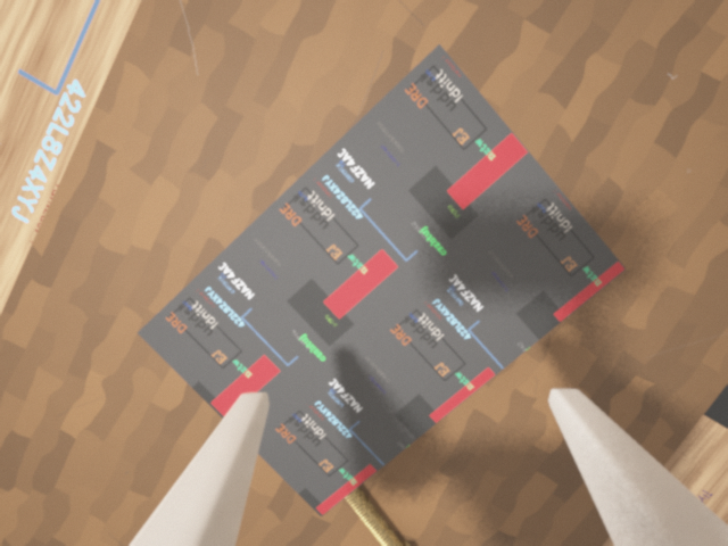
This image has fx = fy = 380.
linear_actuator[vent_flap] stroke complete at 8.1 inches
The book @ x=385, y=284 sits 7.1 inches from the camera.
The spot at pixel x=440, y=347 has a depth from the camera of 7.2 inches.
